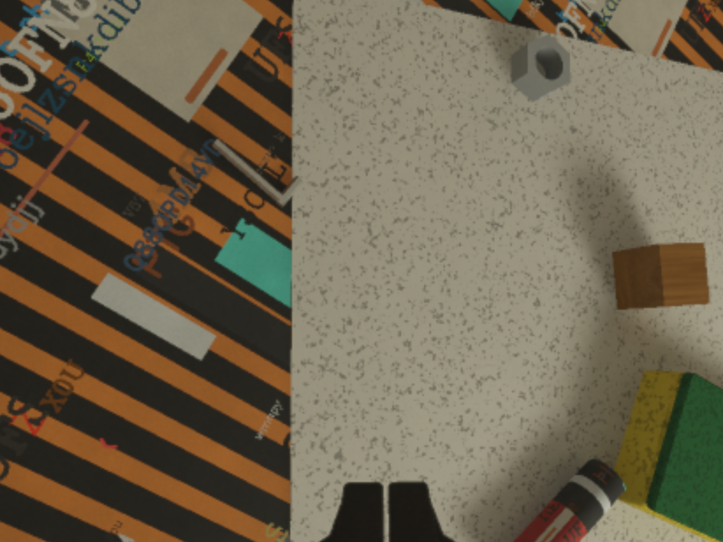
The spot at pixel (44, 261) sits 226 mm from the camera.
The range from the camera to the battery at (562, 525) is 271 mm.
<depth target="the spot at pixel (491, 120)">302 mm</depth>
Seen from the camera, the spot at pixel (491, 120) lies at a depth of 302 mm.
